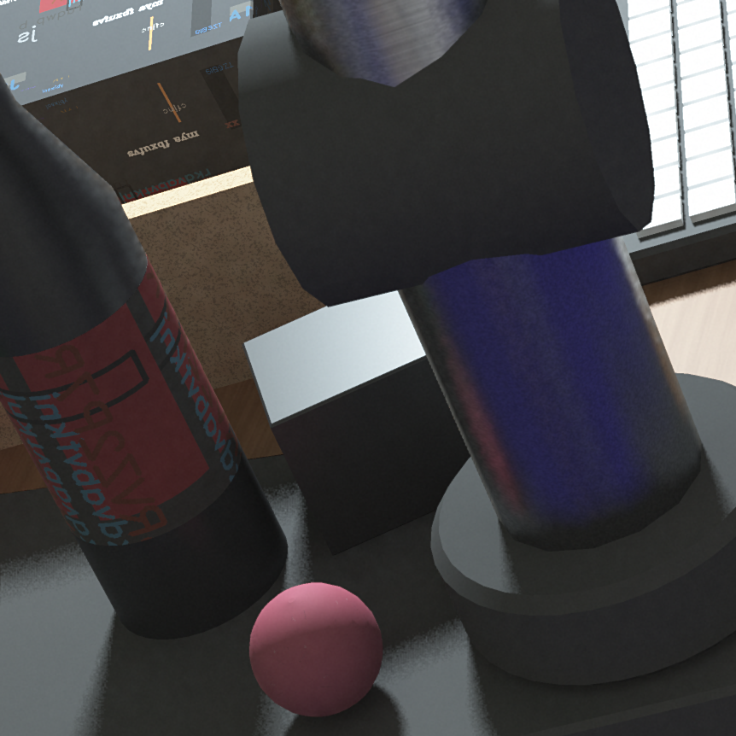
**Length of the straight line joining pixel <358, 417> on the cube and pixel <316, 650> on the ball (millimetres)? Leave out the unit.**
94

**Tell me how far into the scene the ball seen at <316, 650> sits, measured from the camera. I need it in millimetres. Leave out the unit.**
867

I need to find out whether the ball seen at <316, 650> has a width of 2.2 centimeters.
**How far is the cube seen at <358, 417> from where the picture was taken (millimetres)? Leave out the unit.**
931

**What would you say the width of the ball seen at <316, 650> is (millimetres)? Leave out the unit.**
39

